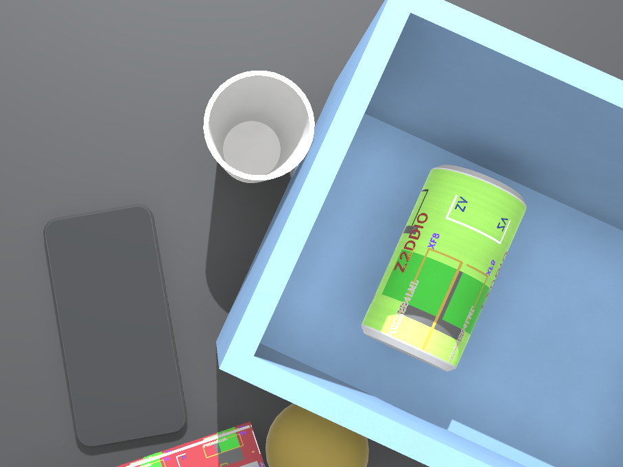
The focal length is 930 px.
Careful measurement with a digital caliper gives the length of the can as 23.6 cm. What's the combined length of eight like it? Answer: 188.8 cm
